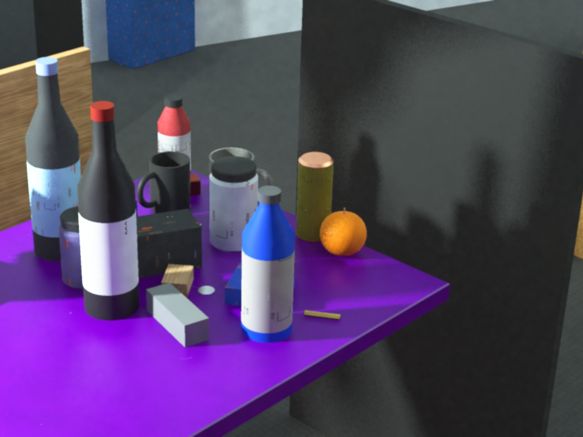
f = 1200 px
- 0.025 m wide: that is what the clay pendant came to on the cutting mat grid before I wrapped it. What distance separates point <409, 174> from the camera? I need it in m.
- 2.19 m
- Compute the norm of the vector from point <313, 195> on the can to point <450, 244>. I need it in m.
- 0.45 m
